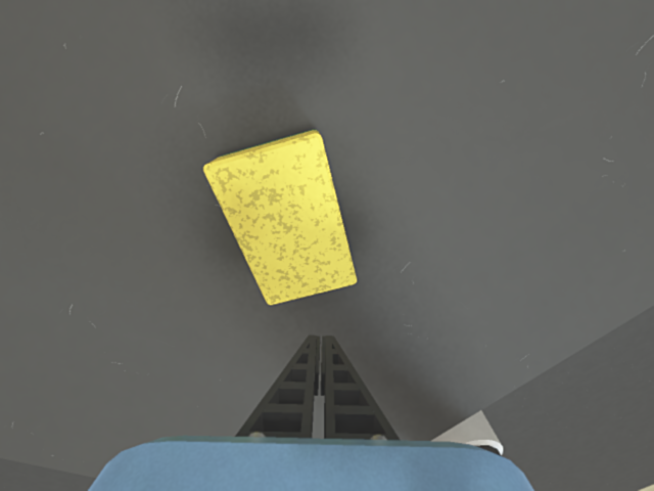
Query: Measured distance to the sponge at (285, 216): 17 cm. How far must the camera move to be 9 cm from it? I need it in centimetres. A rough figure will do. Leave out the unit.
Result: 8
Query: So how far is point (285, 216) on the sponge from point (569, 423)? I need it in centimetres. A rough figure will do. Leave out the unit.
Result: 287
